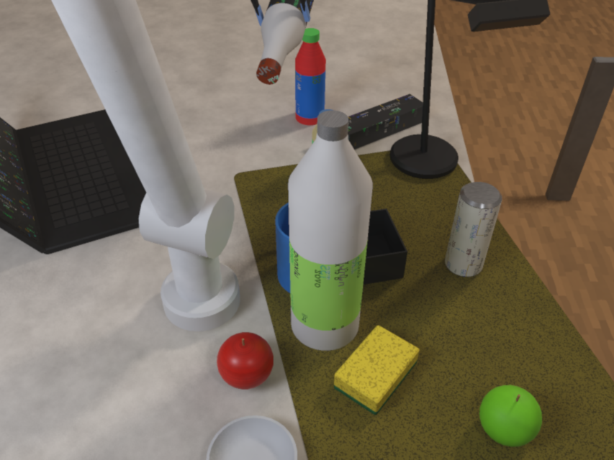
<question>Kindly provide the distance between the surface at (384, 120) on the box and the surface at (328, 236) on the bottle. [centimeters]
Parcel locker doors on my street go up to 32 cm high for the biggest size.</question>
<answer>51 cm</answer>
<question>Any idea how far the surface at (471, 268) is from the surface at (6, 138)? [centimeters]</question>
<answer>79 cm</answer>
